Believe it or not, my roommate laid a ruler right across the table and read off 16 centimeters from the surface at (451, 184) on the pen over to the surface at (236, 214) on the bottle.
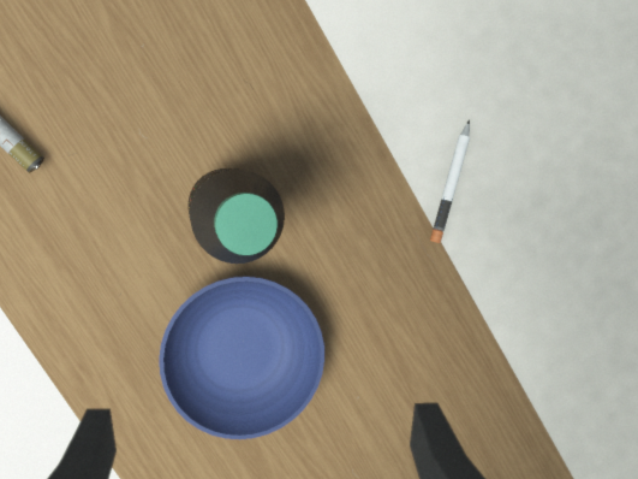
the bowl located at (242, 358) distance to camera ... 33 centimeters.
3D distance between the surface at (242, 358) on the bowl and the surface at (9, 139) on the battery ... 16 centimeters.
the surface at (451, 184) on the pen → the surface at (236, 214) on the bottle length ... 16 centimeters.
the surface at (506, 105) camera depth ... 35 centimeters.
